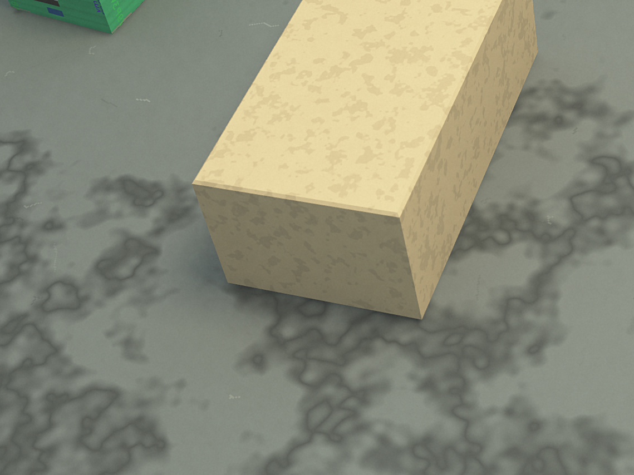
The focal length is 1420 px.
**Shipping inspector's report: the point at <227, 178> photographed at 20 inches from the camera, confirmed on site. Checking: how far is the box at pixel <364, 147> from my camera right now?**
19.9 inches

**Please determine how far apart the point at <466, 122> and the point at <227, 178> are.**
3.7 inches

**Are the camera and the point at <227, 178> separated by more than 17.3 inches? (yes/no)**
yes

